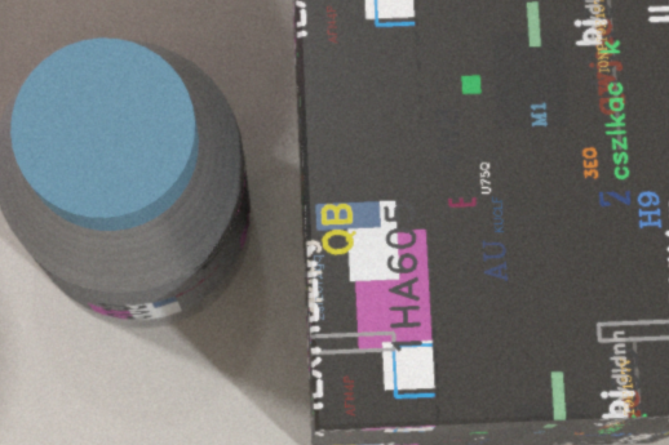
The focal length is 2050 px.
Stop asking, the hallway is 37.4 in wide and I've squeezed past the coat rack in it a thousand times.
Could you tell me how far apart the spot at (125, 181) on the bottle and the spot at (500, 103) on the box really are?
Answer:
2.5 in
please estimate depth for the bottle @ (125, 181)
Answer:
13 in
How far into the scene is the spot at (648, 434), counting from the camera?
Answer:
15.1 in
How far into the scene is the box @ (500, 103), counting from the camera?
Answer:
13.6 in
